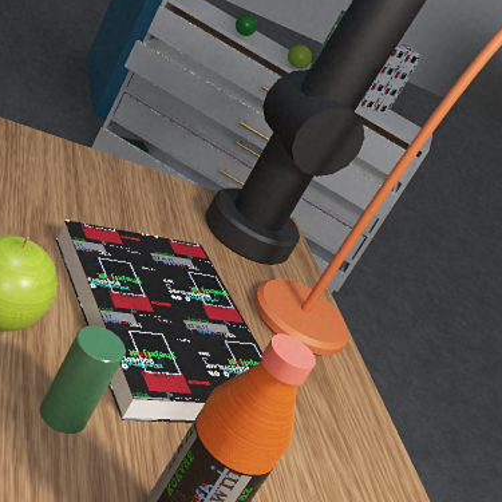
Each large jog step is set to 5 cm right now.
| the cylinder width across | 3.6 cm. |
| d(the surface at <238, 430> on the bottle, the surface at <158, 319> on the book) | 27.1 cm. |
